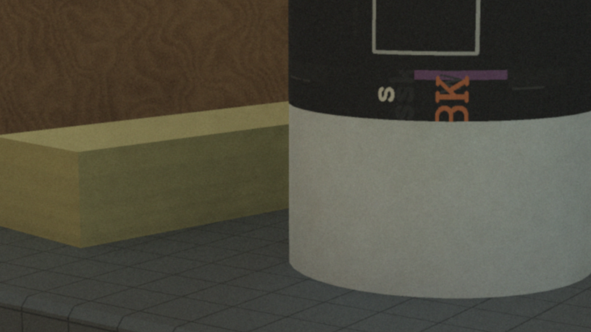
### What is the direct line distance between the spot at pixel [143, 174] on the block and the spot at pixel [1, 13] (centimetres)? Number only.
18.3

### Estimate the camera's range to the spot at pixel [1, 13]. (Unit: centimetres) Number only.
52.1

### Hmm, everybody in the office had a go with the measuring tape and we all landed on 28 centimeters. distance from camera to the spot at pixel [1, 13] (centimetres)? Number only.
28

